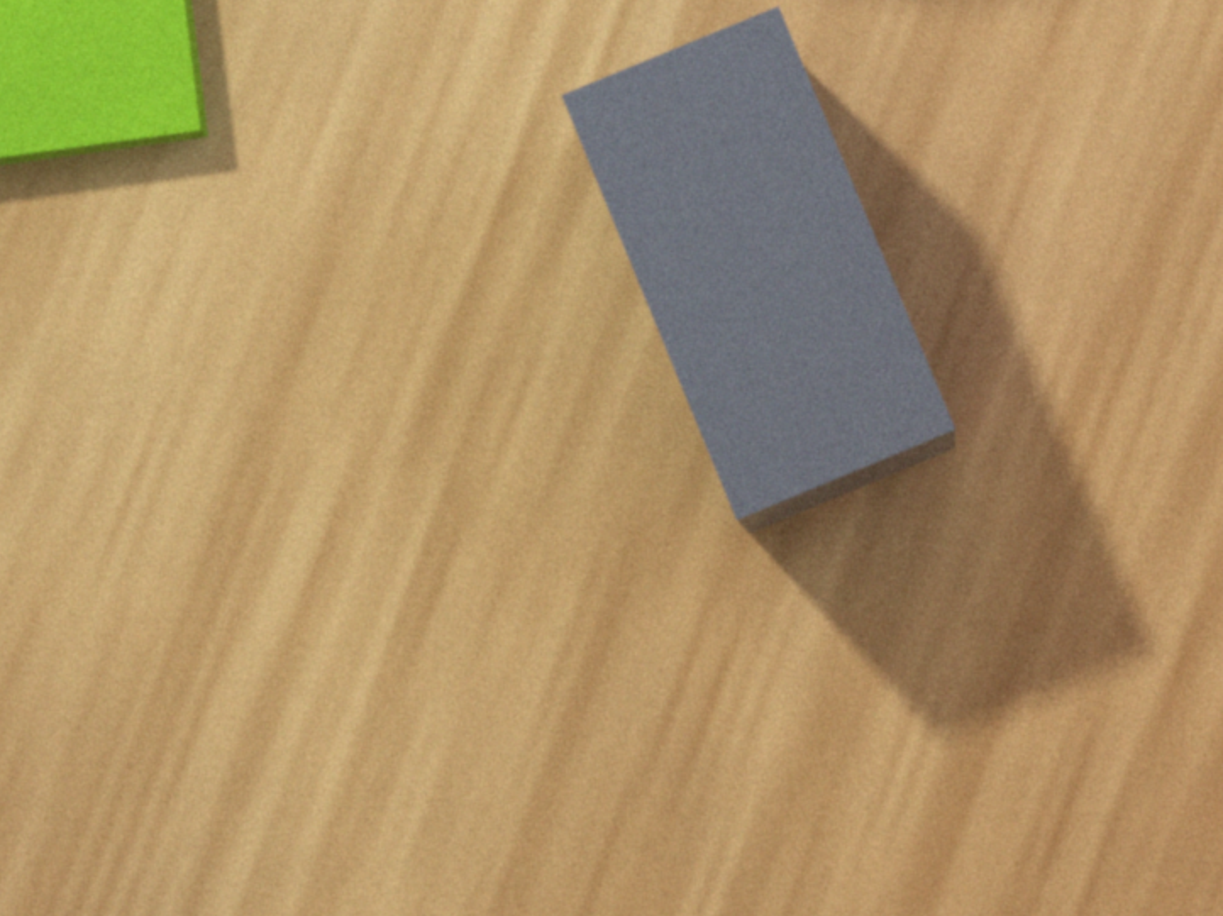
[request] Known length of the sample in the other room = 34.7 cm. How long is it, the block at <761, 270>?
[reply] 4.2 cm
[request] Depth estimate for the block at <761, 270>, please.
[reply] 36 cm
